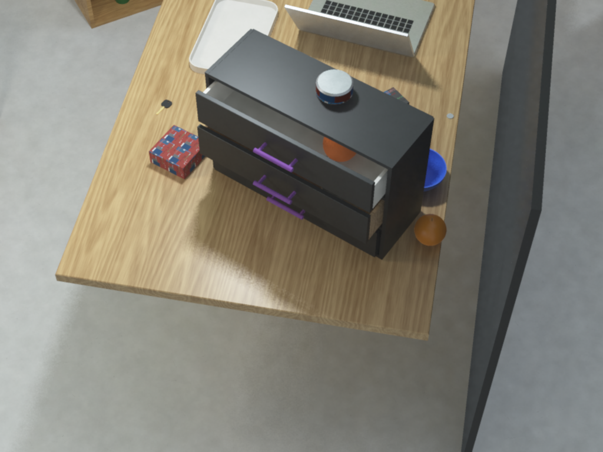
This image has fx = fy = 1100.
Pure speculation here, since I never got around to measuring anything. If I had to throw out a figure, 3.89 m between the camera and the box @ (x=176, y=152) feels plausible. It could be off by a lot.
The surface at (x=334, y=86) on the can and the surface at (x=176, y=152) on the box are 0.52 m apart.
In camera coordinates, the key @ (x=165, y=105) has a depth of 2.96 m.
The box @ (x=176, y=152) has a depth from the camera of 2.81 m.
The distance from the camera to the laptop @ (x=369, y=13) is 3.18 m.
